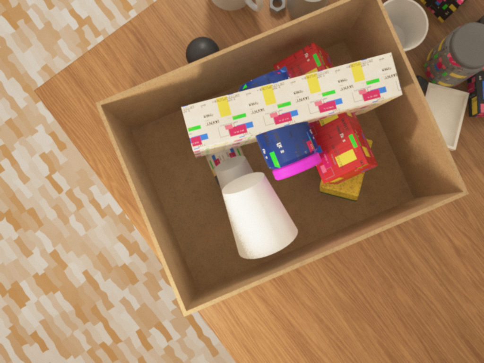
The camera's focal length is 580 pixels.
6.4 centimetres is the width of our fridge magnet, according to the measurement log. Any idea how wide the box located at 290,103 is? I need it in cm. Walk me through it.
Distance ≈ 74.5 cm
Edge pixels: (286, 80), (297, 122)
Size in the image = sqrt((297 - 286)^2 + (122 - 80)^2) = 43 px
Real size = distance * size in the image / focal length = 74.5 * 43 / 580 = 5.5 cm
